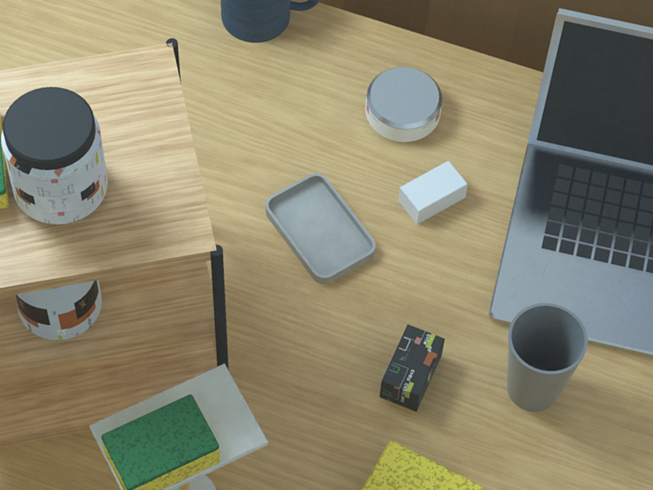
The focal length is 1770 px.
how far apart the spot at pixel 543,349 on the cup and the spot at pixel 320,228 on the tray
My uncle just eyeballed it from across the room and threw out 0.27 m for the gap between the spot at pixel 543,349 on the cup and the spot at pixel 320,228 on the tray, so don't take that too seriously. 0.28 m
